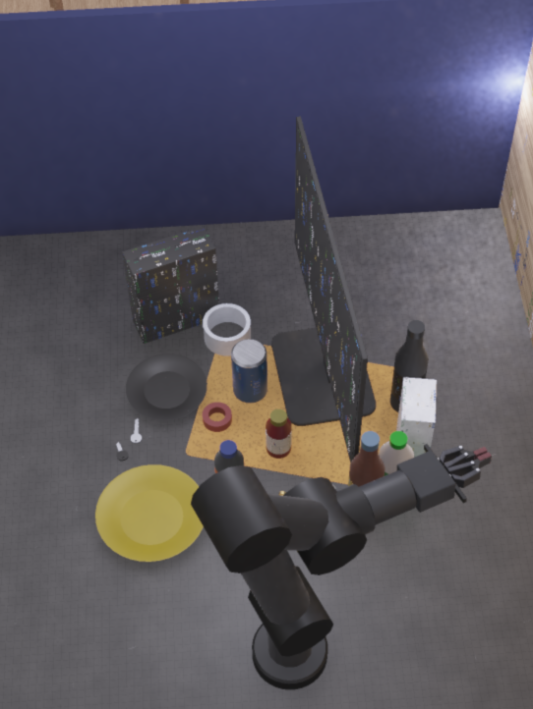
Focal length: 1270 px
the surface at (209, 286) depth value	2.43 m
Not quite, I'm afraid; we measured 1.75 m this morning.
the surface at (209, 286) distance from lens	1.75 m
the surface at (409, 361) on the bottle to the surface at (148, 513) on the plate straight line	0.39 m
